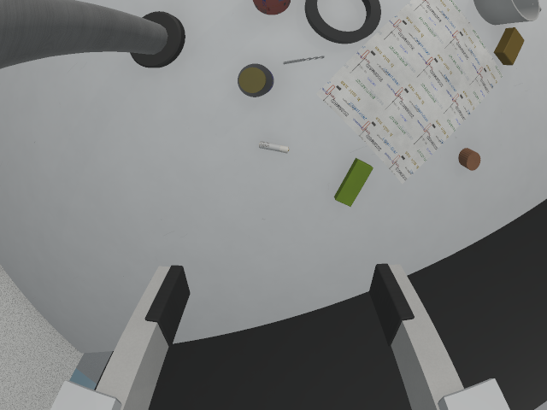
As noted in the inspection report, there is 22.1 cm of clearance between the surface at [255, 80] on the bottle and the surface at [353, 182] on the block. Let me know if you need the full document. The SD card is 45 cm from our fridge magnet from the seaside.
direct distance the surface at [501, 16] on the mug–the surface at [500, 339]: 61 cm.
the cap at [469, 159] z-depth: 36.3 cm.
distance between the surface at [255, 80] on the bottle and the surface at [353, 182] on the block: 22.1 cm.
